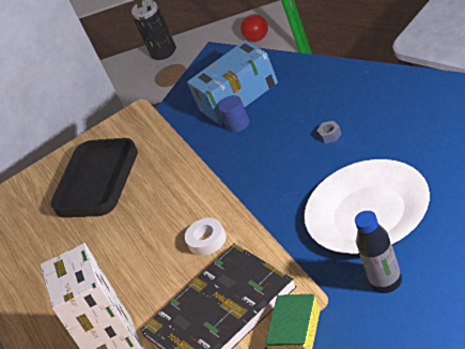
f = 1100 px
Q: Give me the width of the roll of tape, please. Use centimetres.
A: Approx. 6 cm.
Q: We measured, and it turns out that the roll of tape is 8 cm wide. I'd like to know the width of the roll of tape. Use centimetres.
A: 8 cm.
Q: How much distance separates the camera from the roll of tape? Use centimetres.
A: Approx. 228 cm.
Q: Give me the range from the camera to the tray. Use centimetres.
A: Approx. 257 cm.
